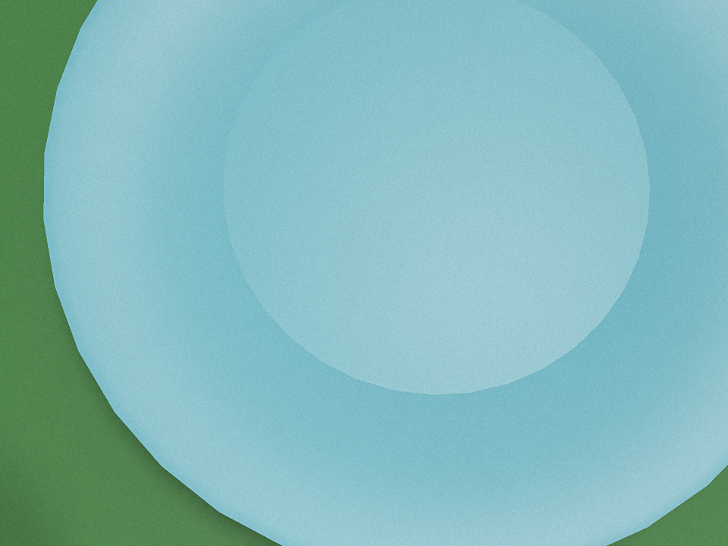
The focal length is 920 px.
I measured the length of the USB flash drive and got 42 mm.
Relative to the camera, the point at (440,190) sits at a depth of 226 mm.
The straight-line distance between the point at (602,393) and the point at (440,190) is 62 mm.
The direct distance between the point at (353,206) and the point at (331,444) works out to 58 mm.
